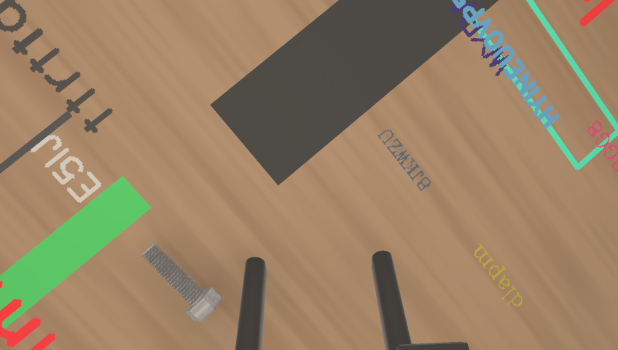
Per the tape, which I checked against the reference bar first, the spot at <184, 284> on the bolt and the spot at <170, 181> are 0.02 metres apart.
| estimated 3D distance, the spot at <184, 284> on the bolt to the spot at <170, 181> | 0.02 metres |
